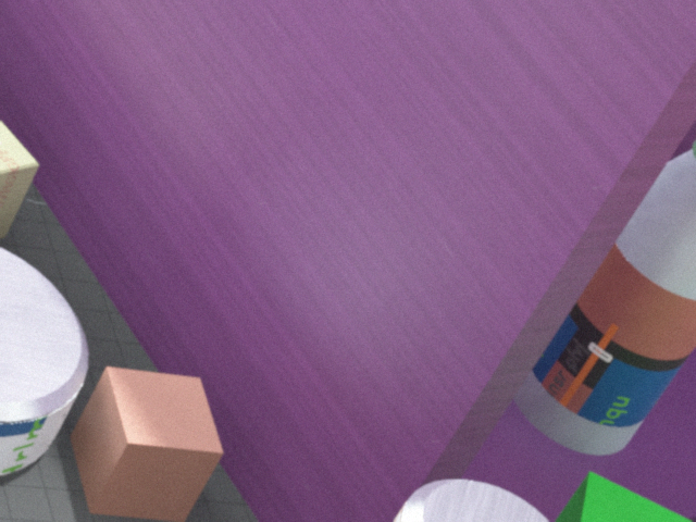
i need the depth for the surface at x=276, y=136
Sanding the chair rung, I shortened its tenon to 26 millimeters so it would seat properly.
851 millimeters

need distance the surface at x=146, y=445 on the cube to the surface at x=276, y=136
109 millimeters

